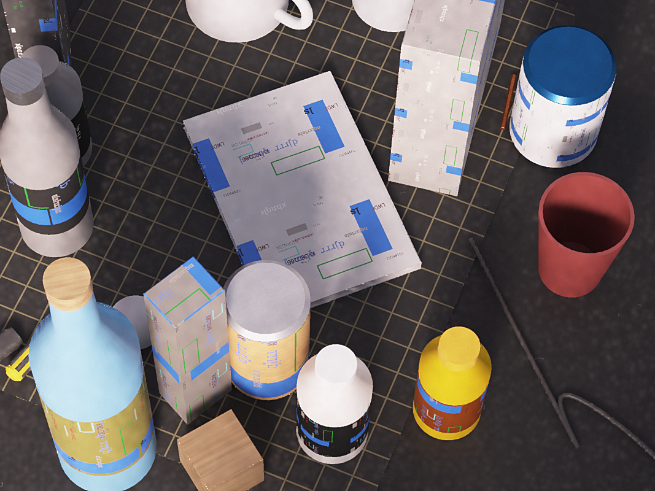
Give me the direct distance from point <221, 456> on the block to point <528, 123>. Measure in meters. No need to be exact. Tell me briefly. Roughly 0.4 meters.
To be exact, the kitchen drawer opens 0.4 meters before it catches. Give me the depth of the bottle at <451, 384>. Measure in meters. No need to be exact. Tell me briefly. Depth: 1.4 meters.
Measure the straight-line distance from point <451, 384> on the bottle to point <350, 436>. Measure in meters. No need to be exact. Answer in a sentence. I get 0.1 meters.
